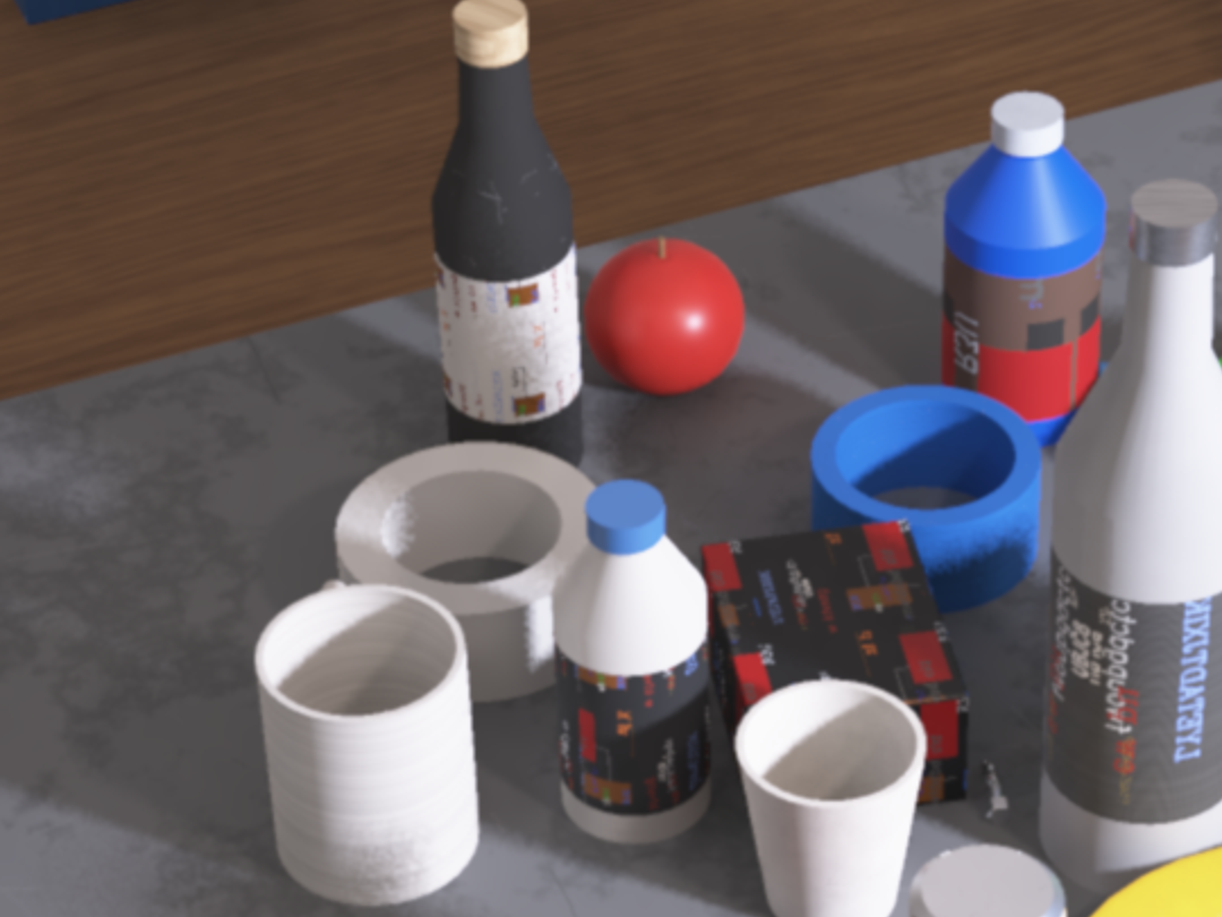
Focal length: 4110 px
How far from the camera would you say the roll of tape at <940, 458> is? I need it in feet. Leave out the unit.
5.9
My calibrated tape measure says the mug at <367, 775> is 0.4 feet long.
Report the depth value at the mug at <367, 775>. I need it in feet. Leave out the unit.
5
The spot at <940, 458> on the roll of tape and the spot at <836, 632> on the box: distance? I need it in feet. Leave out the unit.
0.6
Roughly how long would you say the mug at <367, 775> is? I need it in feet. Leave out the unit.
0.4
